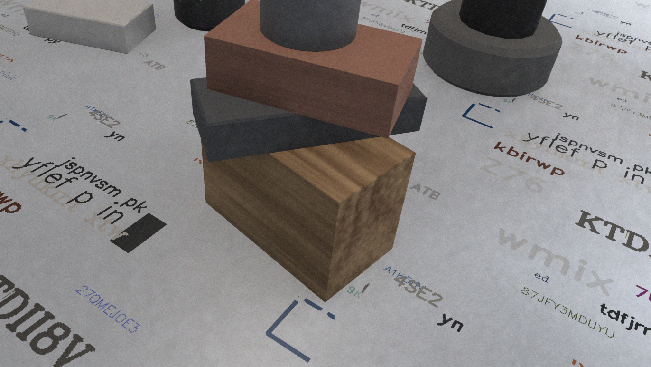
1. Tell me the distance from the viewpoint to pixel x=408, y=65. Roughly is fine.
7 inches.
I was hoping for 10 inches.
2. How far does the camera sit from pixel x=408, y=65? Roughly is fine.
Somewhere near 7 inches.
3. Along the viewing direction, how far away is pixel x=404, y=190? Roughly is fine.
Maybe 9 inches.
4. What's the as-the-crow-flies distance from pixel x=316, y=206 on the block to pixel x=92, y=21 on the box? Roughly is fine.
10 inches or so.
